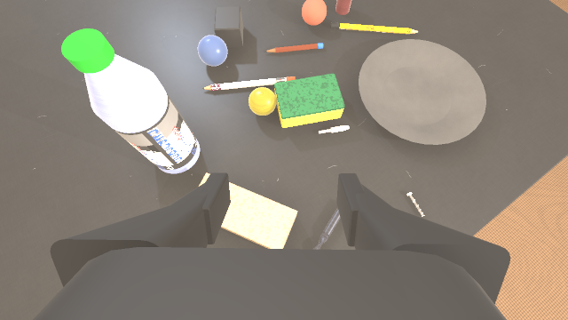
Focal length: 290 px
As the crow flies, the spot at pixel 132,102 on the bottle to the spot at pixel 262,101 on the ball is 7 inches.
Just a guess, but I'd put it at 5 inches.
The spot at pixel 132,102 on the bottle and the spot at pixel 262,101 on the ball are 7 inches apart.
